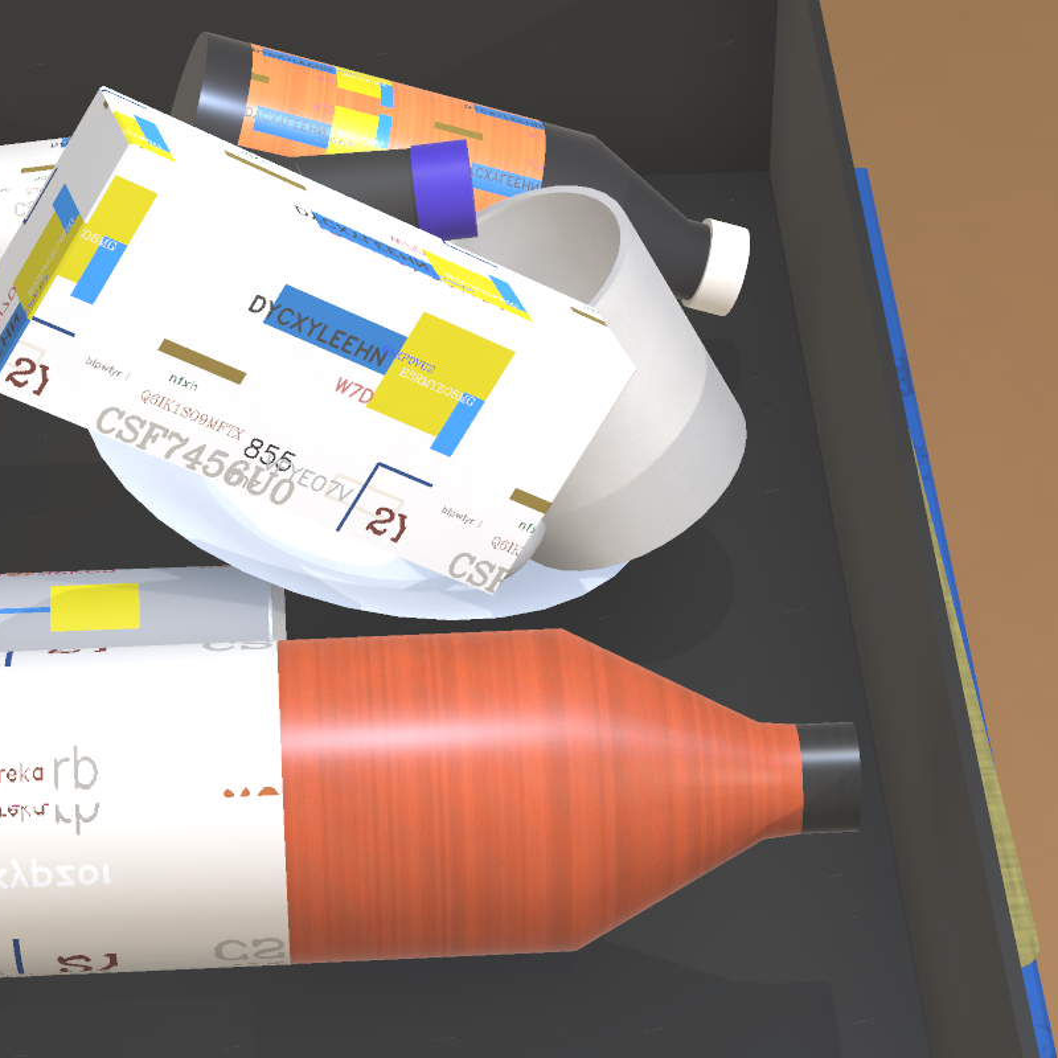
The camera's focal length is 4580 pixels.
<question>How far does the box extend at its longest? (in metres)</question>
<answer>0.17</answer>
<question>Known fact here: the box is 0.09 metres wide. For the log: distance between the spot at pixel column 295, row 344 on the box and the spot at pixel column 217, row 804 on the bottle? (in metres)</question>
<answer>0.14</answer>
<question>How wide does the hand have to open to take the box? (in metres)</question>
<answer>0.09</answer>
